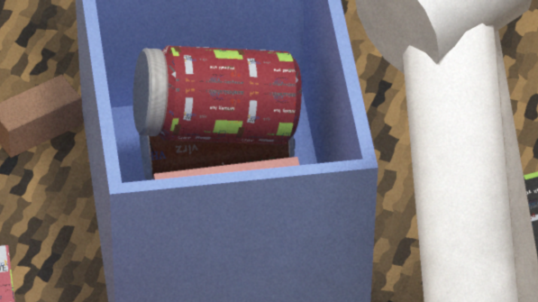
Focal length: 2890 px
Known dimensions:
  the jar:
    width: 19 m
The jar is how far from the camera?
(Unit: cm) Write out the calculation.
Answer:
19 m can't be right, so I'll go by the picture.
Physical size: about 7.4 cm
Edges: (215, 142), (219, 47)
Apparent size = sqrt((219 - 215)^2 + (142 - 47)^2) = 95 px
Distance from the camera = focal length * physical size / apparent size = 2890 * 7.4 / 95 = 225.1 cm
